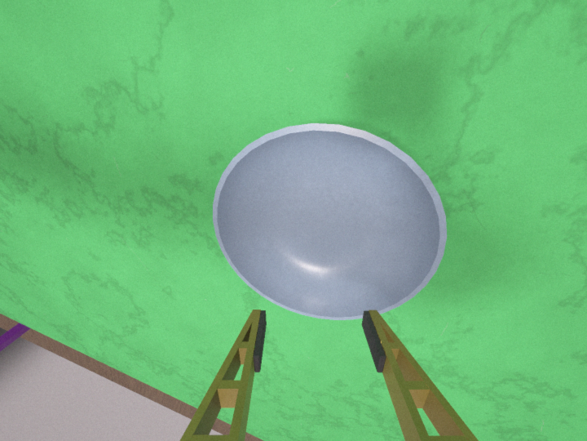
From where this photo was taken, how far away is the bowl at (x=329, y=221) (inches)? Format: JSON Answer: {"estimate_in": 6.2}
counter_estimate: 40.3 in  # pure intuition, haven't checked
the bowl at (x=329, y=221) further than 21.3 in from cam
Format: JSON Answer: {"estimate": false}
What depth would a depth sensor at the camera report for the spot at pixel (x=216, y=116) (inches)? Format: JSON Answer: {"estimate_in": 5.7}
